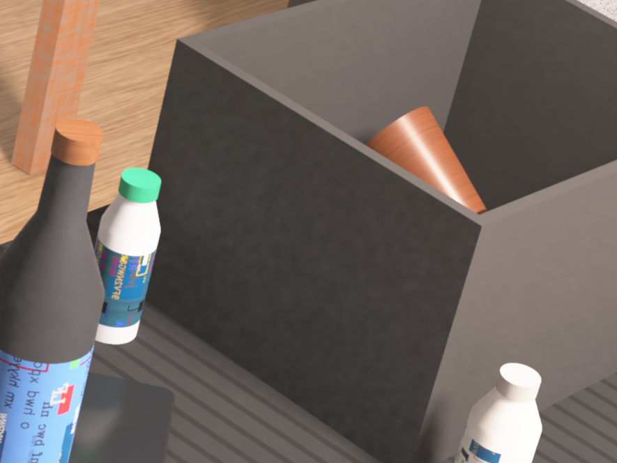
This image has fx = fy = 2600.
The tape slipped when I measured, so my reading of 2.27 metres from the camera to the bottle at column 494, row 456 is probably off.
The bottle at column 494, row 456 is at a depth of 1.84 metres.
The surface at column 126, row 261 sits 1.95 metres from the camera.
